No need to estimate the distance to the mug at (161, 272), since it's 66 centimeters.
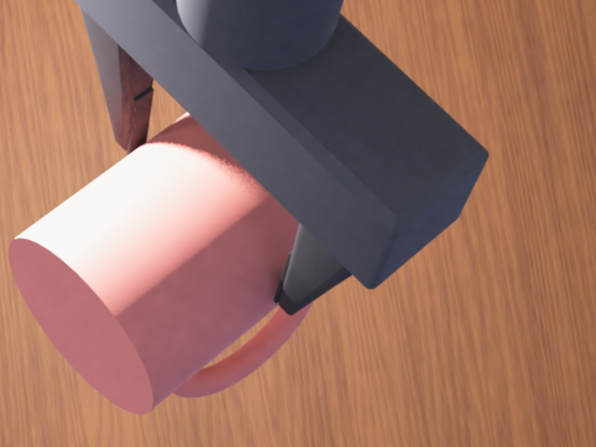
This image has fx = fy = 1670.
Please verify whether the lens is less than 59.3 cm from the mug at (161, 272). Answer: Nope.
